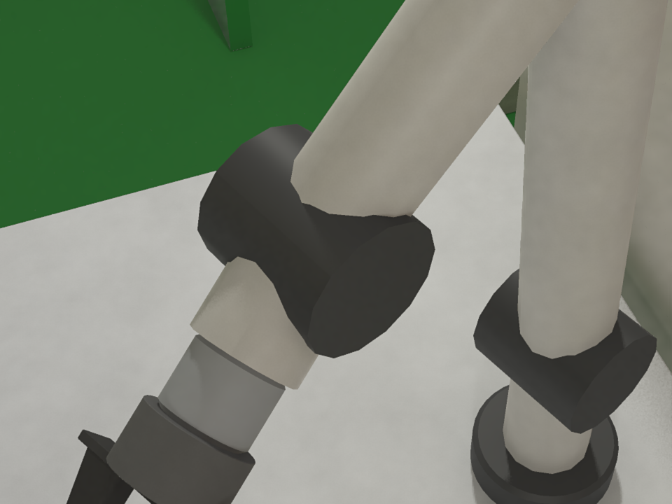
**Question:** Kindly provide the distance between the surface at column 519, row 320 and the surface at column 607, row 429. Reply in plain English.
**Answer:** It's about 17 cm.

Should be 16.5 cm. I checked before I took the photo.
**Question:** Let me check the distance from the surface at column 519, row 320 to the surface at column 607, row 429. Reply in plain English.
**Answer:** No need to estimate: it's 16.5 cm.

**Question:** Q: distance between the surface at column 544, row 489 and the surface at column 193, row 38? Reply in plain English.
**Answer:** 180.4 cm

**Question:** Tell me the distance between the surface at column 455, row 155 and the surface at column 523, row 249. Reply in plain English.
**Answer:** 17.2 cm

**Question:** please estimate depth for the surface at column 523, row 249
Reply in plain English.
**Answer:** Depth: 72.4 cm.

